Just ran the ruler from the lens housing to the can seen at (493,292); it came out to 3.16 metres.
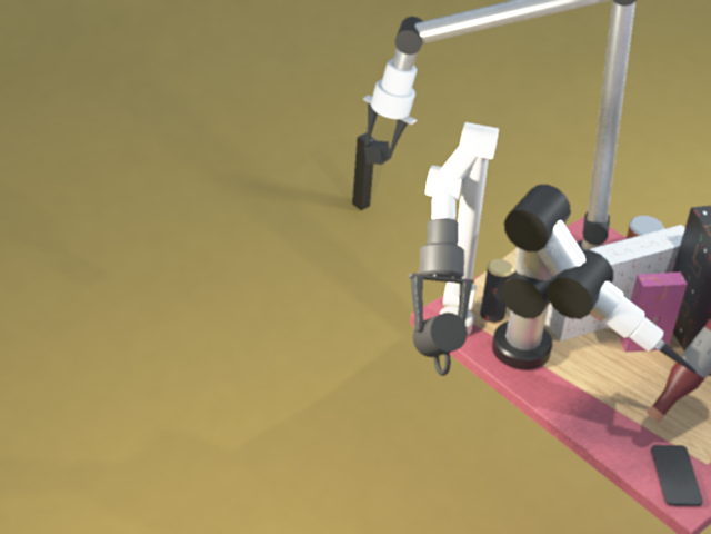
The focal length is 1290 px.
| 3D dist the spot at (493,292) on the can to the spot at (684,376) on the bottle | 0.52 metres |
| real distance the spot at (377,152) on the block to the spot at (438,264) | 0.7 metres |
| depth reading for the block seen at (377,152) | 3.34 metres |
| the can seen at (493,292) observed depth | 3.16 metres |
